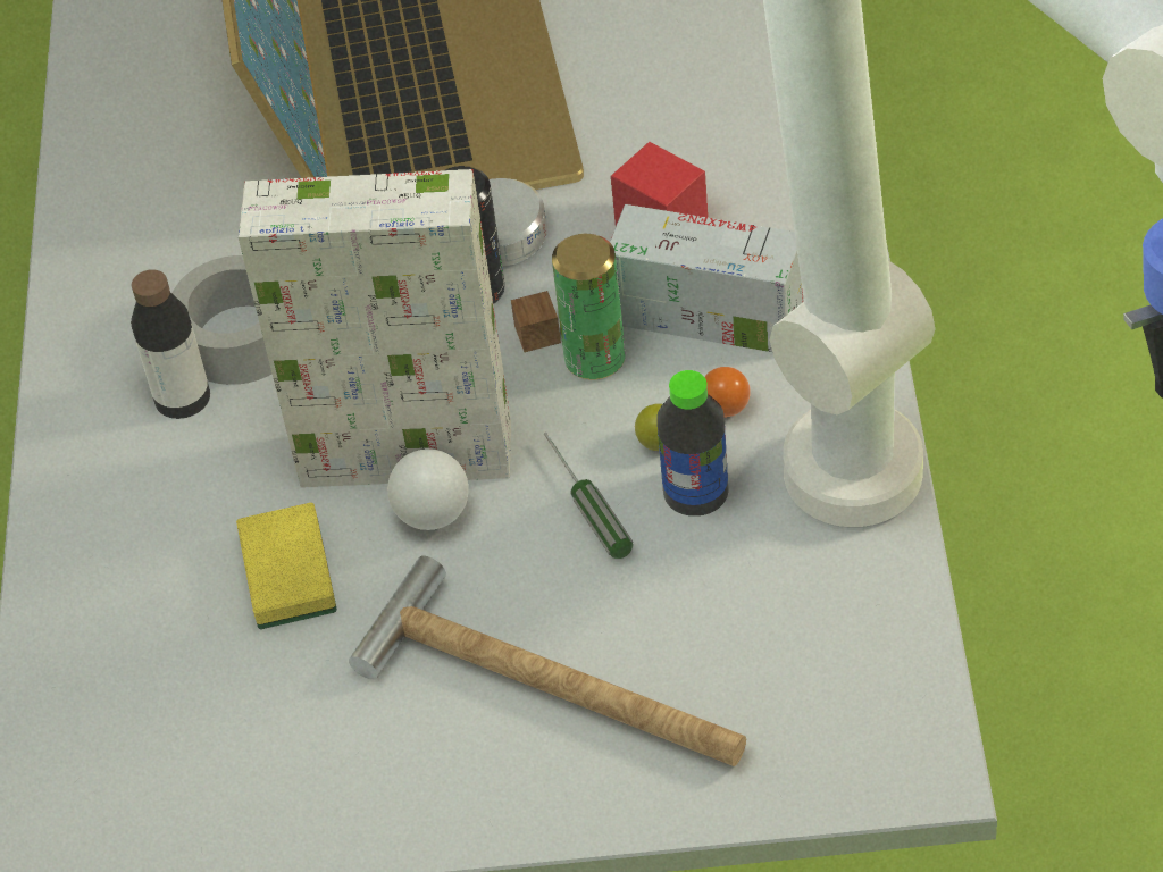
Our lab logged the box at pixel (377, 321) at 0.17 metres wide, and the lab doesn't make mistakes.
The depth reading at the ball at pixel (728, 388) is 2.13 metres.
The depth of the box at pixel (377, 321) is 2 metres.
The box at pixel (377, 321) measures 0.17 metres across.
